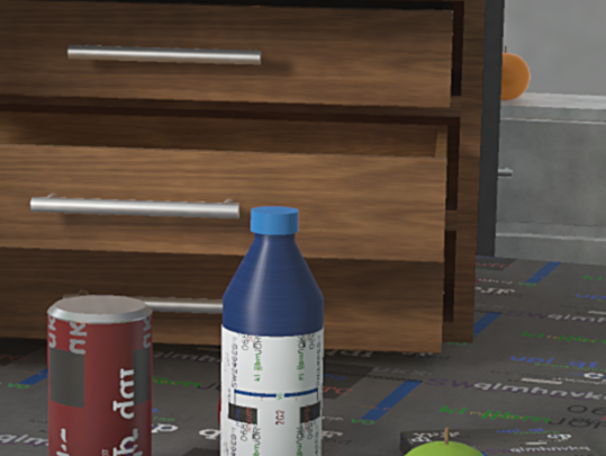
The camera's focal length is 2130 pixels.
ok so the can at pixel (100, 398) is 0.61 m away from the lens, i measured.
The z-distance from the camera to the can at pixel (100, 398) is 0.61 m.
